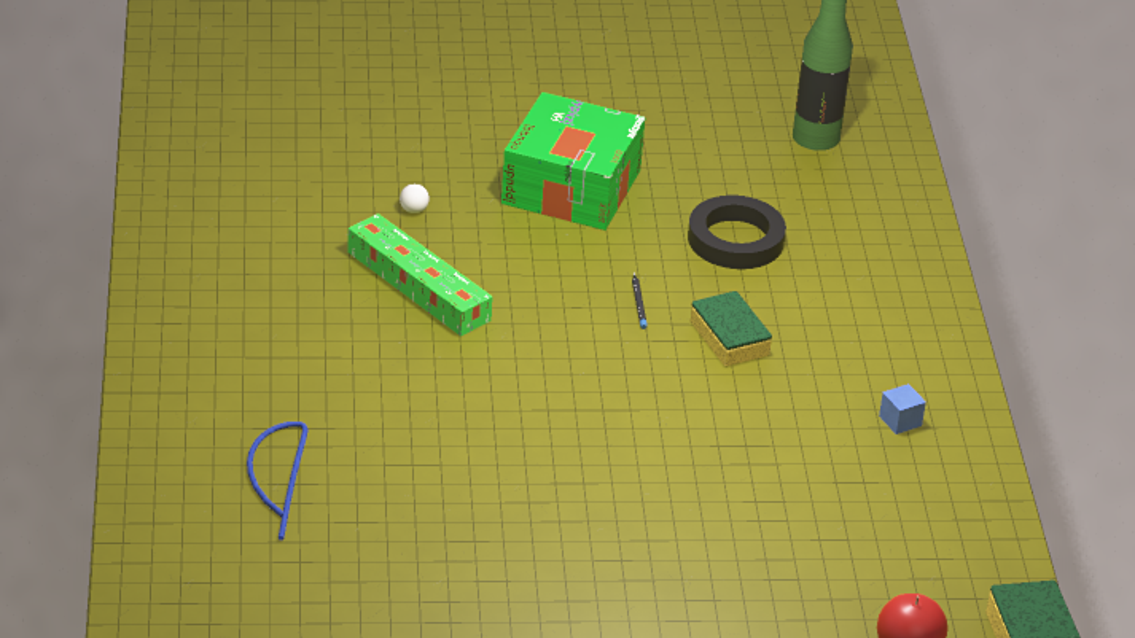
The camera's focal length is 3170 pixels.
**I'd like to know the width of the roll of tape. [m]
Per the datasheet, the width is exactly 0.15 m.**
0.15 m

